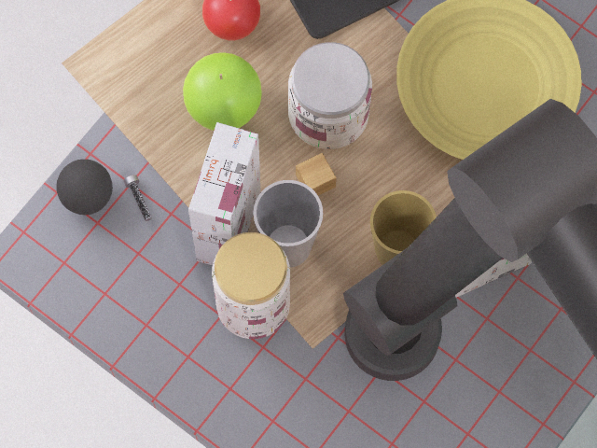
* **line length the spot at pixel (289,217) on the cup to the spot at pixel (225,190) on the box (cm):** 16.1
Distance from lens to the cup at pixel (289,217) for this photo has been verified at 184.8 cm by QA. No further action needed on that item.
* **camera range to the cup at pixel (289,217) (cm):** 184.8
